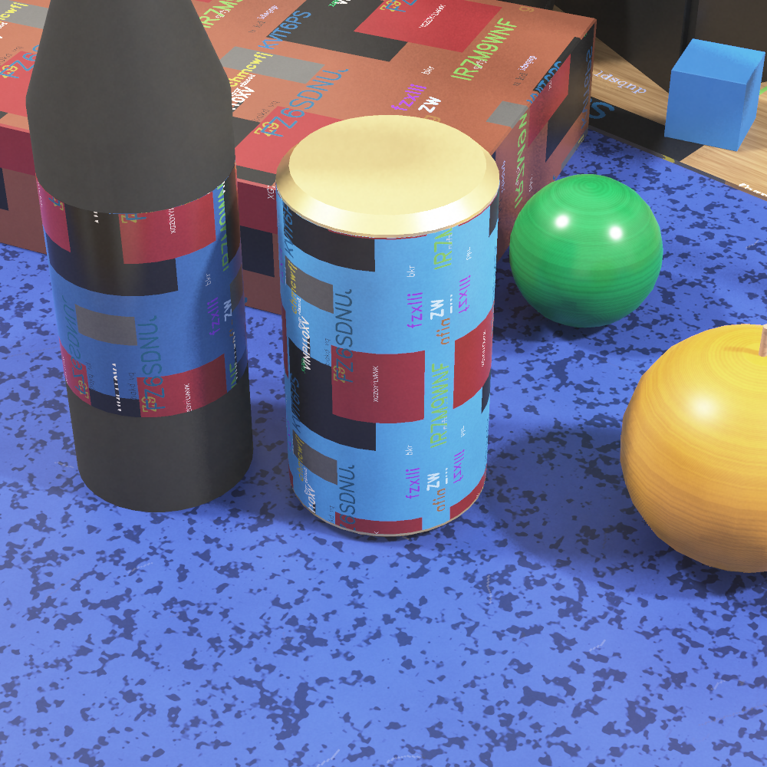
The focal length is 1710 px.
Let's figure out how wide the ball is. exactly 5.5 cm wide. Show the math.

Physical span = 5.5 cm (your figure)
There's nothing to calculate: the width is 5.5 cm.
